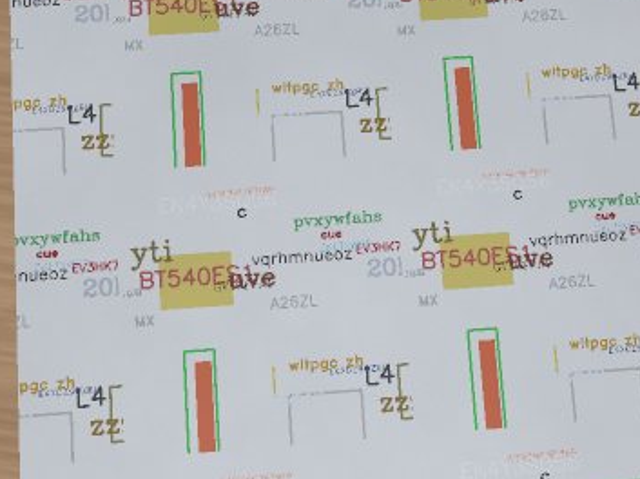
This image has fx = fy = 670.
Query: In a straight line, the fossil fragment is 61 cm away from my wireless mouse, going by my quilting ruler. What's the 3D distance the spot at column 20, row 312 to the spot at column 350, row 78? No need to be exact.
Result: Approx. 11 cm.
